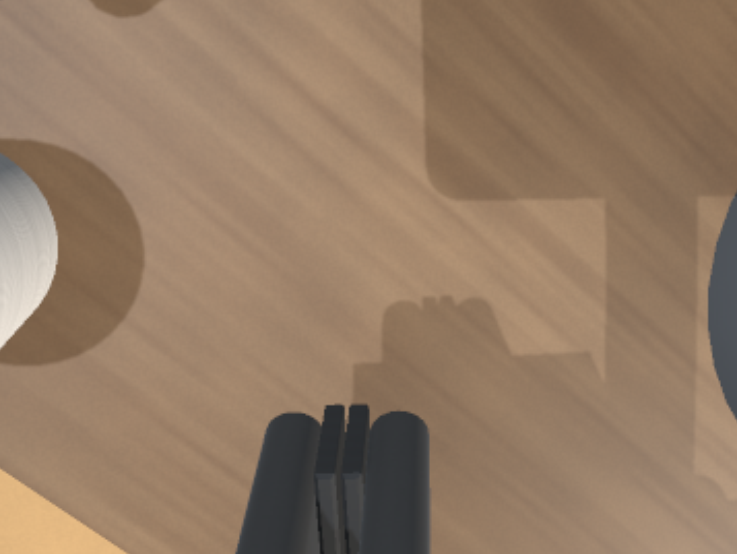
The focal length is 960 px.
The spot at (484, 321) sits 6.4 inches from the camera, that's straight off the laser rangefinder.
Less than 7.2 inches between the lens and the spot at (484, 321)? Yes.
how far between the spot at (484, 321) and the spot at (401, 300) About 0.6 inches.
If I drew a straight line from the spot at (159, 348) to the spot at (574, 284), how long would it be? About 2.7 inches.
